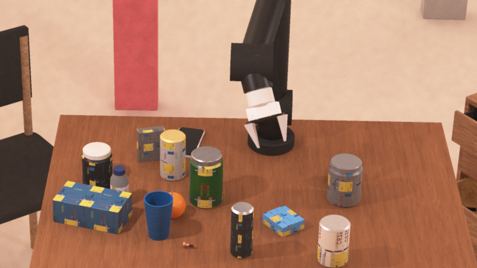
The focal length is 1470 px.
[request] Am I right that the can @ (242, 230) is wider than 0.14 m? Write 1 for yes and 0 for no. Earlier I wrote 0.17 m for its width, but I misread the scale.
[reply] 0.
